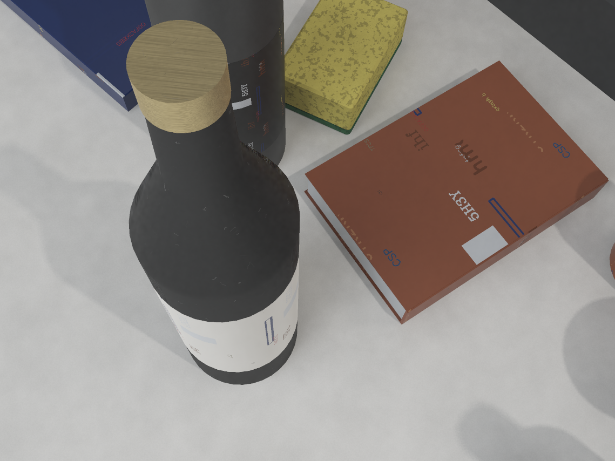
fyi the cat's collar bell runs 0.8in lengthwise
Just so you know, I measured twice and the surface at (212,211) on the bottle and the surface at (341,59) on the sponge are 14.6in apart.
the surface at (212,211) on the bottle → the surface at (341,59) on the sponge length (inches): 14.6
